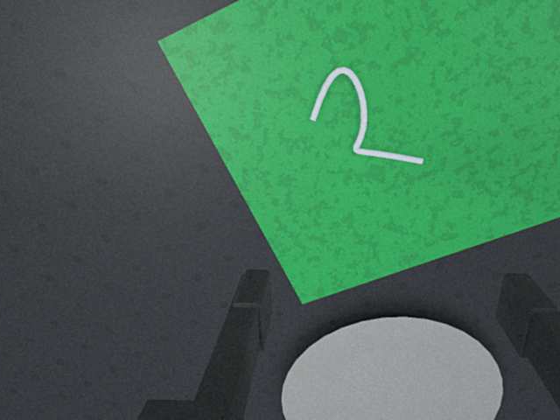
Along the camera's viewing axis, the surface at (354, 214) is 36 centimetres out.
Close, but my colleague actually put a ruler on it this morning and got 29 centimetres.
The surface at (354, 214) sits 29 centimetres from the camera.
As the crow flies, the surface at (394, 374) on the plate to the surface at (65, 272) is 29 centimetres.
